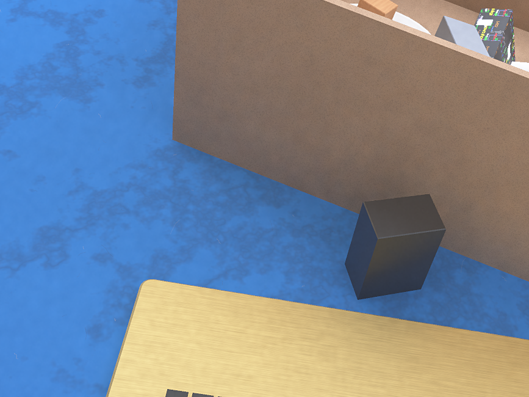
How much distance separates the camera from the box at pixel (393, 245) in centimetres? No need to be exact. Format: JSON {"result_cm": 68}
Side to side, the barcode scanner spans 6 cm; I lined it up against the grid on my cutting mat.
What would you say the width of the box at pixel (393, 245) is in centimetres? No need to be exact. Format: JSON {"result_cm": 9}
